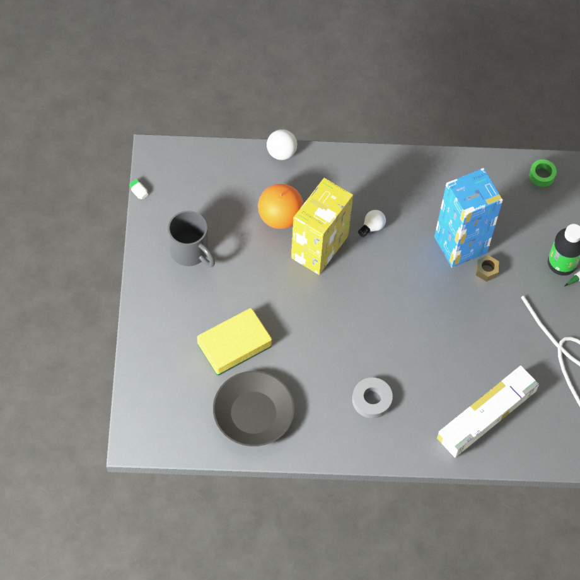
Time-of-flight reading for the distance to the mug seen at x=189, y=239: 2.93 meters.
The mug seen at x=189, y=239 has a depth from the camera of 2.93 meters.
